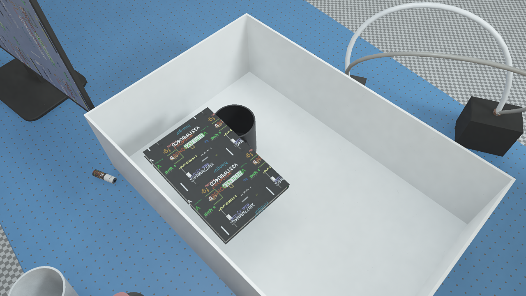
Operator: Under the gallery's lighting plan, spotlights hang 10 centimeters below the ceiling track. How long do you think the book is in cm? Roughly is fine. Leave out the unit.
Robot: 22
